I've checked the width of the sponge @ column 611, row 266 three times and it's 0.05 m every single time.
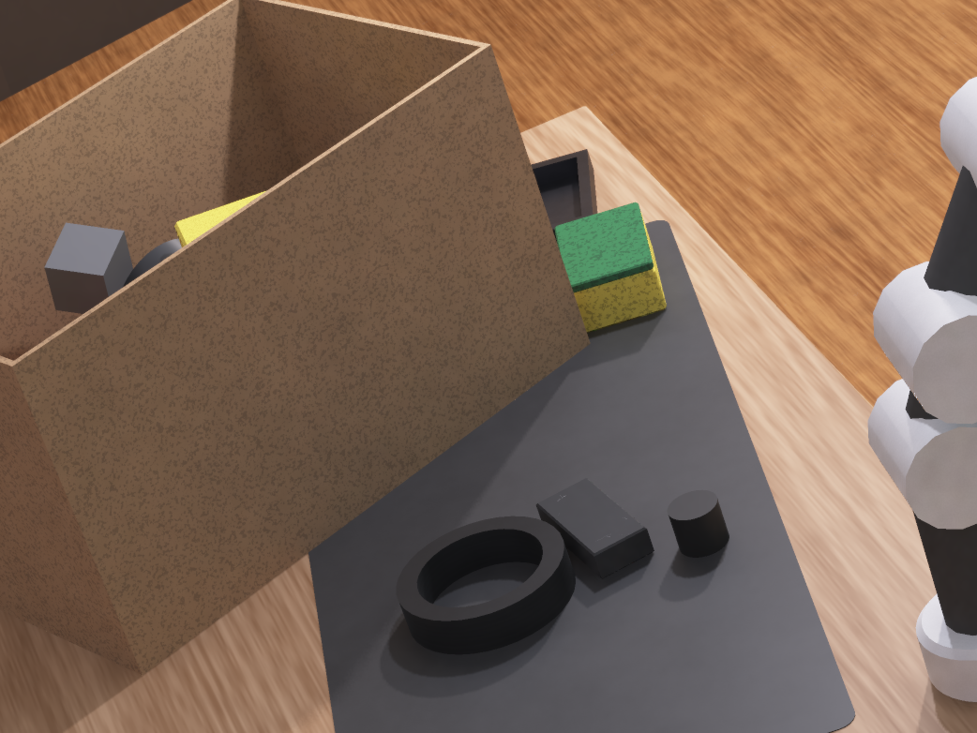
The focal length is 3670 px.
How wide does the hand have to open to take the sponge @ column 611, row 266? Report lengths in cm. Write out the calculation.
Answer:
Physical size ≈ 5.0 cm (given)
Answer: 5.0 cm
